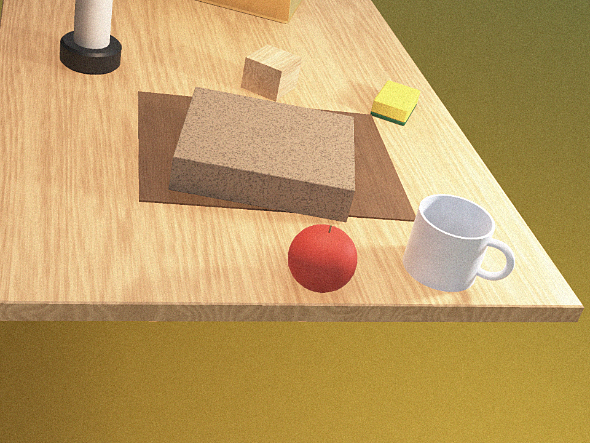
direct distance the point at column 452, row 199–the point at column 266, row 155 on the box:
23.8 cm
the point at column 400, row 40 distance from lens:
332.6 cm
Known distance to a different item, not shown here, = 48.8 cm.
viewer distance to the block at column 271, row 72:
135.1 cm
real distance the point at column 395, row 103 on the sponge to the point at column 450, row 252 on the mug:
42.2 cm
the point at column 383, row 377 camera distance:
181.2 cm
